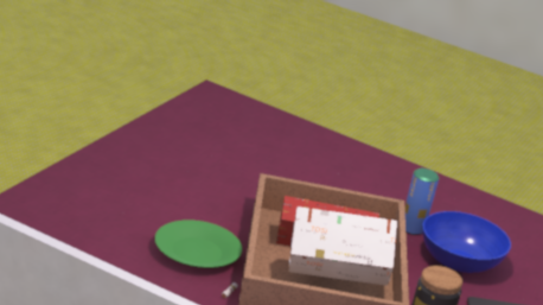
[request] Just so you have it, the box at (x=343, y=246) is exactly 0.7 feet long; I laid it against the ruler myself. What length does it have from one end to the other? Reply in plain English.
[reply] The longest visible dimension of the box at (x=343, y=246) is 0.7 feet.
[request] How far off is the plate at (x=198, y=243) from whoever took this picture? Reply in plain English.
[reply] In camera coordinates, the plate at (x=198, y=243) has a depth of 9.4 feet.
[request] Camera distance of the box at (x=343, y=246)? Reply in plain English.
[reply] In camera coordinates, the box at (x=343, y=246) has a depth of 9 feet.
